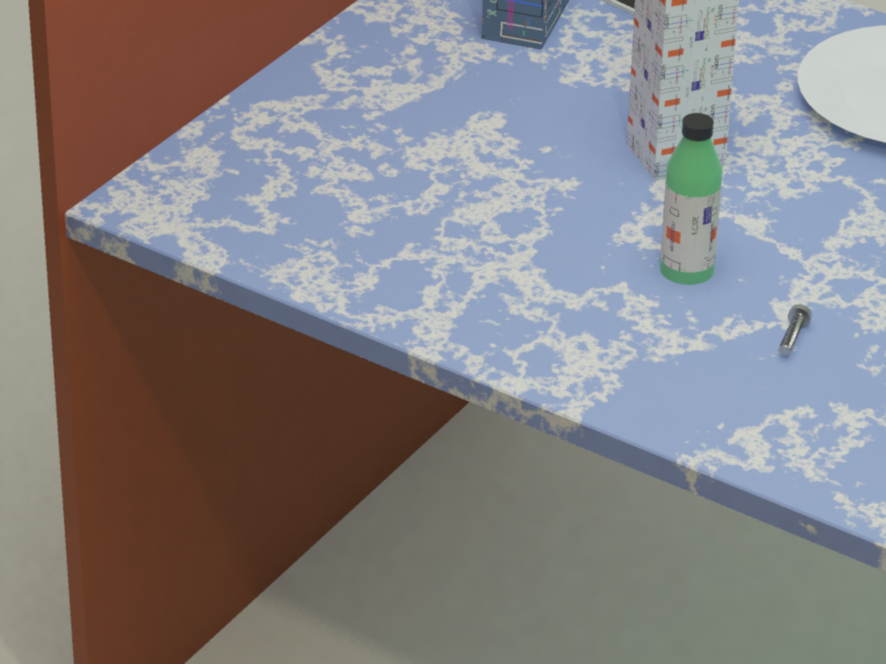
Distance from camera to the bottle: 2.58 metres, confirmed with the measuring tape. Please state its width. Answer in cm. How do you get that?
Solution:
Distance ≈ 258.0 cm (as stated)
Edges: (664, 196), (719, 200)
Span in pixels = √((719 − 664)² + (200 − 196)²) = 55 px
Focal length ≈ 3240 px
Real span = distance × span in pixels ÷ focal length = 258.0 × 55 ÷ 3240 = 4.4 cm
